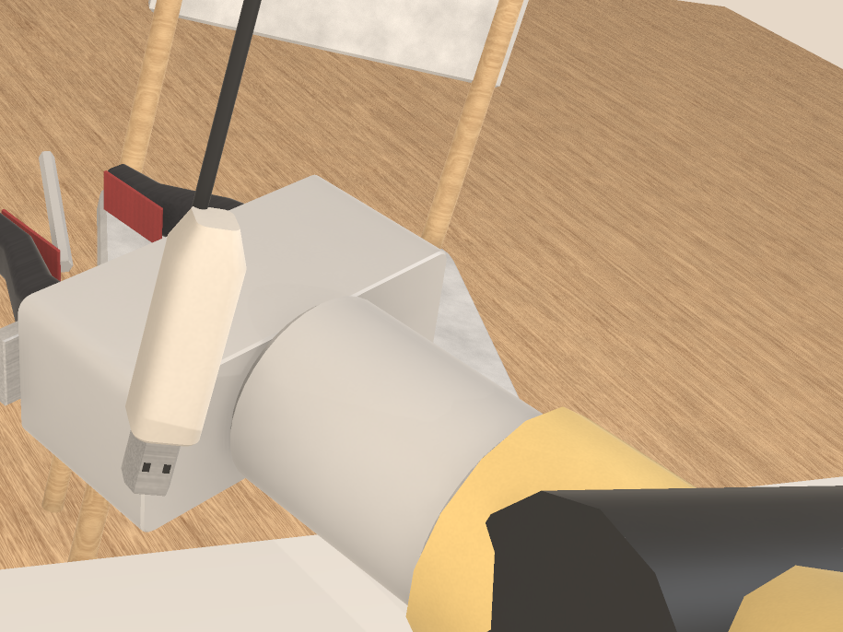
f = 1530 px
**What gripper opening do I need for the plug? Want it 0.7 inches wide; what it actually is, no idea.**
0.5 inches

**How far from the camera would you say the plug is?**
9.6 inches

